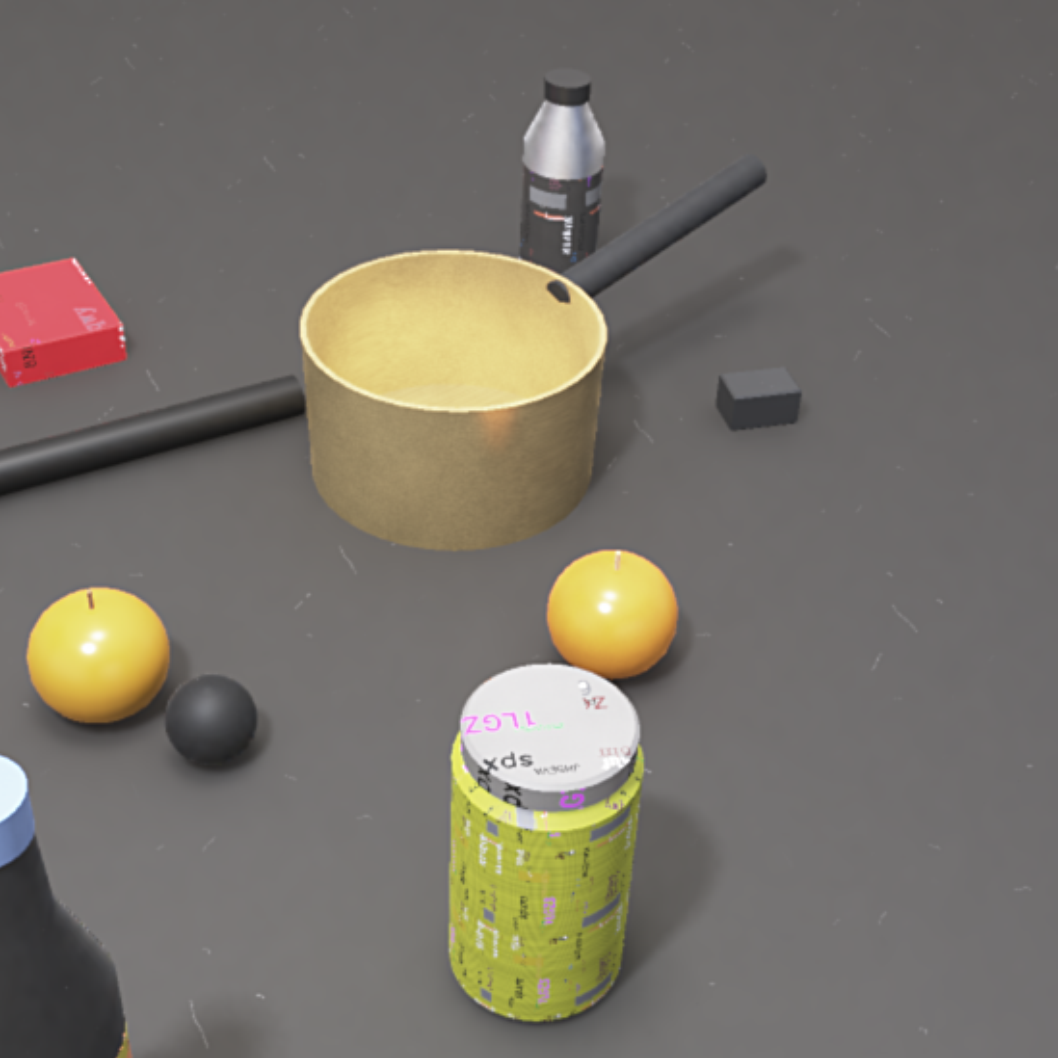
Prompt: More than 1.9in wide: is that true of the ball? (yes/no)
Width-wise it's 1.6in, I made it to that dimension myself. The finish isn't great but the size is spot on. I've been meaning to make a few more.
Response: No.

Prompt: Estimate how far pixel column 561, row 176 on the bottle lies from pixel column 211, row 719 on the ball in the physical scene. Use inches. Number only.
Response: 18.7

